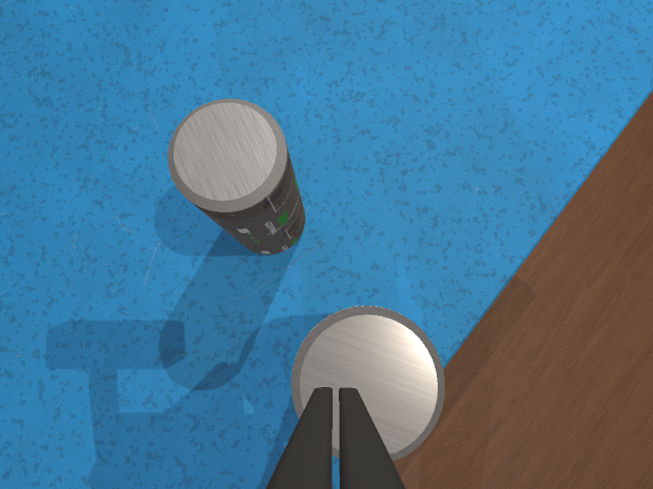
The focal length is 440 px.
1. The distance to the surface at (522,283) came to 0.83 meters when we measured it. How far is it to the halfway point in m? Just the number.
0.415
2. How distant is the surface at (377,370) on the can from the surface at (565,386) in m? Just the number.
0.782
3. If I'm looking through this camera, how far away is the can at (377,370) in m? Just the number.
0.167
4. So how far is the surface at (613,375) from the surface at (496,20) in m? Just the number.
0.744
